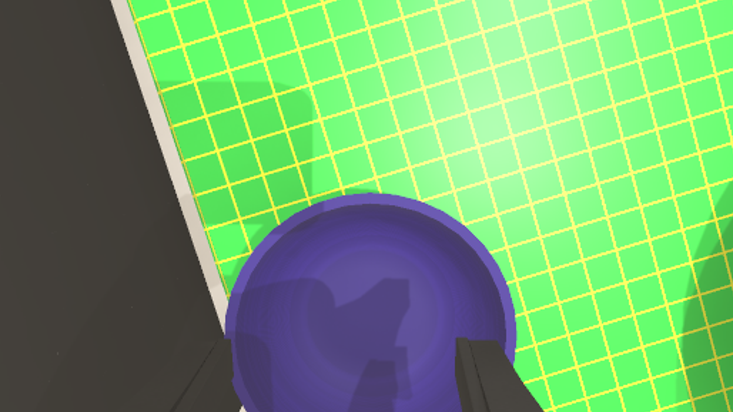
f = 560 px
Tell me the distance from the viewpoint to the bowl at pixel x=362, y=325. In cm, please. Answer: 18.3 cm
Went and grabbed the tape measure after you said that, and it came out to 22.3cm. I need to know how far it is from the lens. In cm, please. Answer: 22.3 cm
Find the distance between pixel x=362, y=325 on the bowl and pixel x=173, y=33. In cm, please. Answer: 13.4 cm
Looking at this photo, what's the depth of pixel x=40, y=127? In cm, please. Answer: 75 cm
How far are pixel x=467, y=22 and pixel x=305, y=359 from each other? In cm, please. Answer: 14.5 cm
